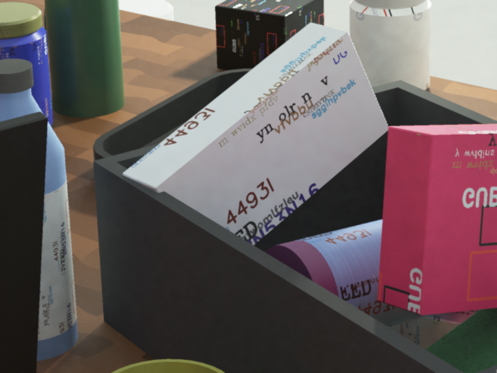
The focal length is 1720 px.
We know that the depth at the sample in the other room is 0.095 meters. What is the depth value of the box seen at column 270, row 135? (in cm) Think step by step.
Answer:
Actual span ≈ 9.2 cm
Opposite edges: (225, 90), (309, 196)
Span in the image = √((309 - 225)² + (196 - 90)²) = 135 px
Depth = focal length · actual span / span in the image = 1720 · 9.2 / 135 = 117.2 cm
